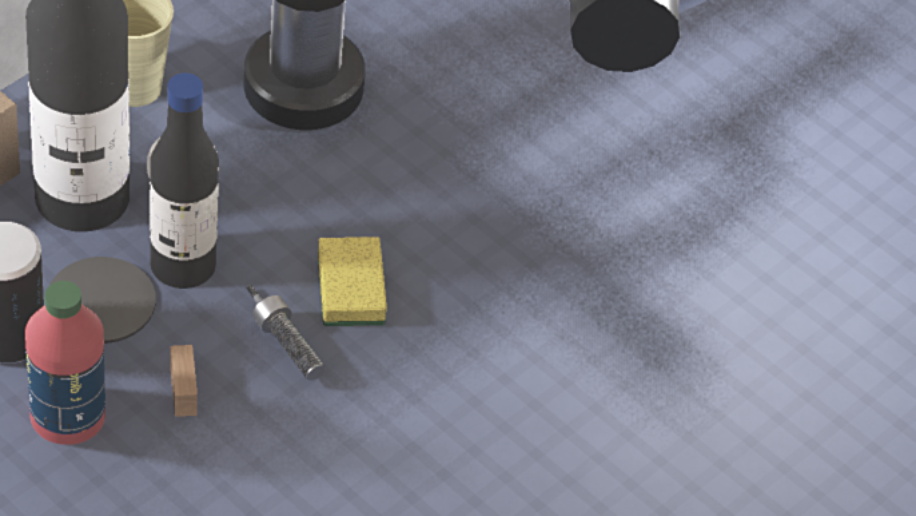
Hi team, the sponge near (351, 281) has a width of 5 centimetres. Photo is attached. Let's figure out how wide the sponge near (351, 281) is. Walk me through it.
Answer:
Actual span = 5.0 cm, as given
There's nothing to calculate: the width is 5.0 cm.
